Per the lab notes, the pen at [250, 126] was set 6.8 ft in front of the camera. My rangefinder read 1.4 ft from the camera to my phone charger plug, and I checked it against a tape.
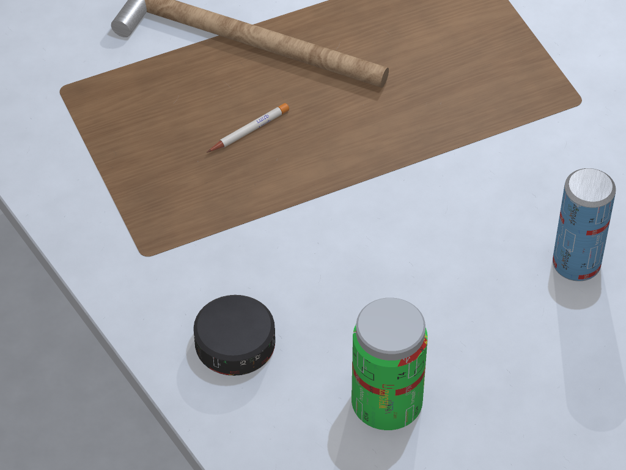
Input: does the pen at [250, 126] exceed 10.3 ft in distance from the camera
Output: no
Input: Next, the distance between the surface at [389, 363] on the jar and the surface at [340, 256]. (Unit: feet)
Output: Straight line: 0.9 ft.
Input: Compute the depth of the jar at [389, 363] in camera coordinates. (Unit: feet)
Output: 5.7 ft from the camera.
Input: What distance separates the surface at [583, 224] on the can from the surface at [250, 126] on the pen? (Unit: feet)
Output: I get 1.4 ft.
